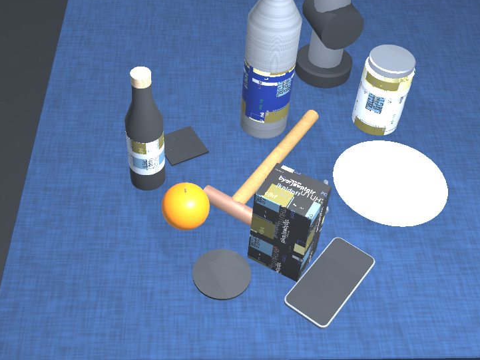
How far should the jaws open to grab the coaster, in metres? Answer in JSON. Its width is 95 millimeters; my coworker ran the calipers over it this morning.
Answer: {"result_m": 0.095}
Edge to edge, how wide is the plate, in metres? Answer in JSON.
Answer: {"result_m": 0.207}
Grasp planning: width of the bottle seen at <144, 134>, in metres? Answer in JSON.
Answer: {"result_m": 0.062}
